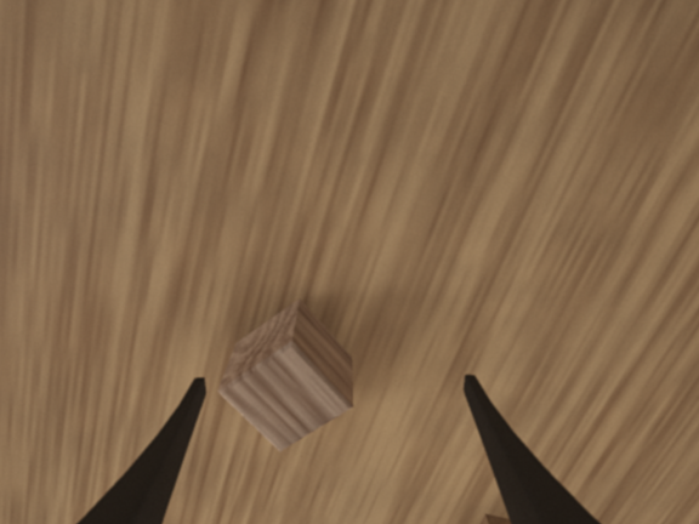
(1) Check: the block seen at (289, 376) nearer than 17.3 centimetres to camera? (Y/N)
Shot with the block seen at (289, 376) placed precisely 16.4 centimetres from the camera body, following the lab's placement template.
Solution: Y.
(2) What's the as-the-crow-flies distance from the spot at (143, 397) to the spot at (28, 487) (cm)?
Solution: 8
